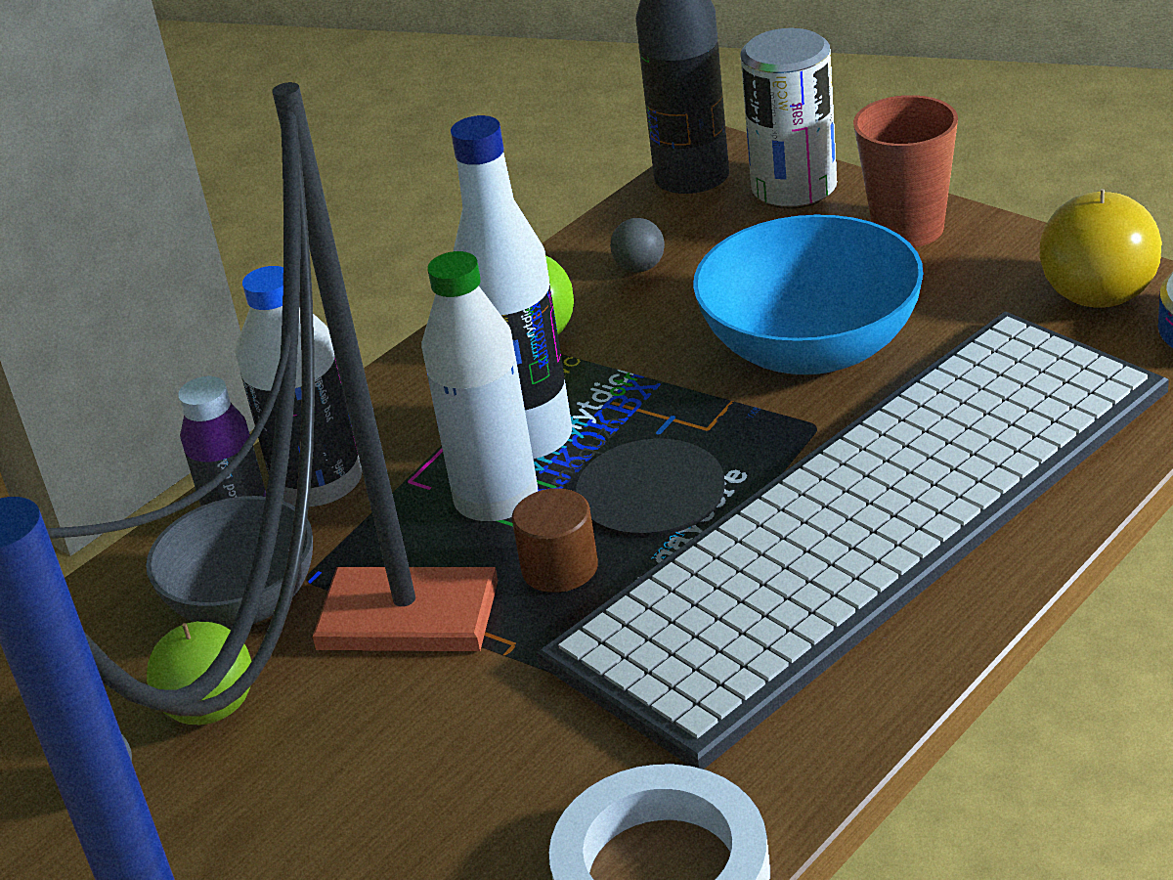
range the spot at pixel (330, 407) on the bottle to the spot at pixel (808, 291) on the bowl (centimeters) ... 36
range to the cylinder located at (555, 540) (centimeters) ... 120
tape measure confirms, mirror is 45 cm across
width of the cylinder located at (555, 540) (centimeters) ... 5
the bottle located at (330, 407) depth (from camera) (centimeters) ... 129
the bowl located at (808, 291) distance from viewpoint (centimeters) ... 143
